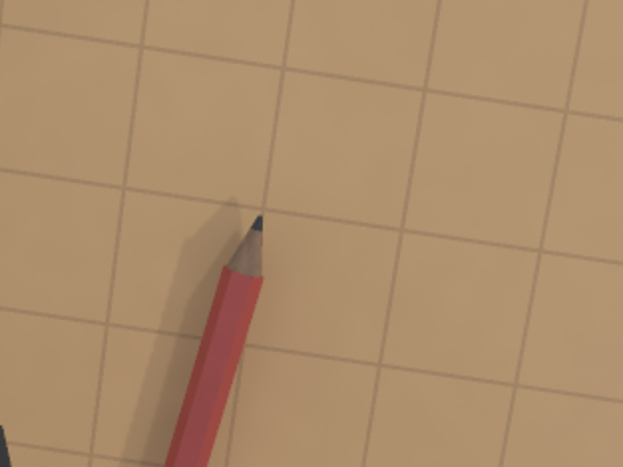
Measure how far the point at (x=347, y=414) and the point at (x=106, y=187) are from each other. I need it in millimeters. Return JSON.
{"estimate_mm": 80}
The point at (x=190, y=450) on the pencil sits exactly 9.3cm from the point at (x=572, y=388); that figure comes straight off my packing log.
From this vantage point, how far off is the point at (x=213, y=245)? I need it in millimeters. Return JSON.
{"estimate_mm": 252}
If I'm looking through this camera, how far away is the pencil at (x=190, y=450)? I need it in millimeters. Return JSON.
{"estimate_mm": 249}
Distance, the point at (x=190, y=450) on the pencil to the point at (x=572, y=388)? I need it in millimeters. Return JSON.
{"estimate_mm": 93}
